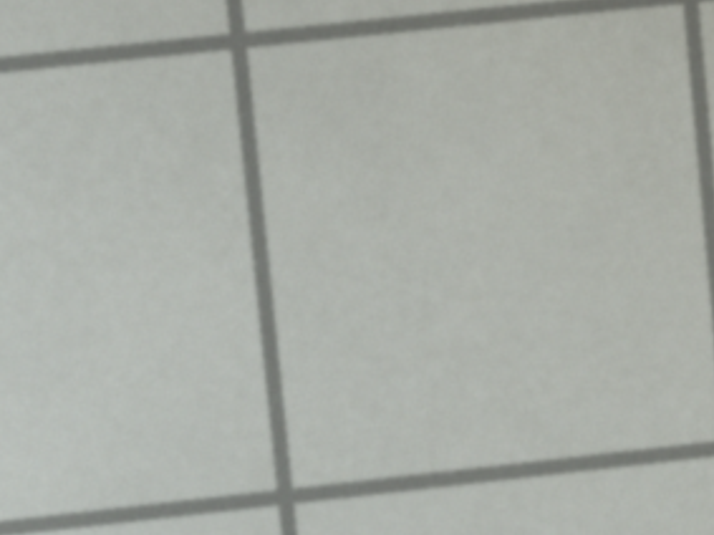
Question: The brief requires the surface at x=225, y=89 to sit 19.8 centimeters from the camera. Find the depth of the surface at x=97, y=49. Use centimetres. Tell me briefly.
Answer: Depth: 15.3 centimeters.

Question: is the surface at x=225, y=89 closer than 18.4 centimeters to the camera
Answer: yes

